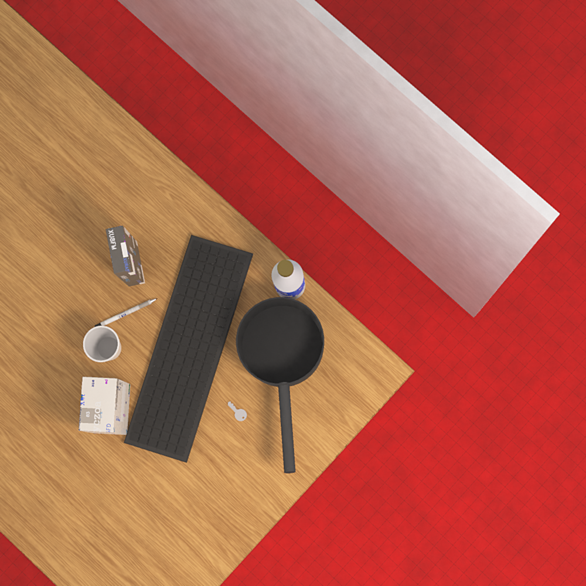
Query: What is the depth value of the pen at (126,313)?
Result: It's about 8.9 ft away.
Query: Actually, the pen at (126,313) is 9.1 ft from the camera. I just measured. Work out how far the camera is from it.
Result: From what you told me, 9.1 ft.
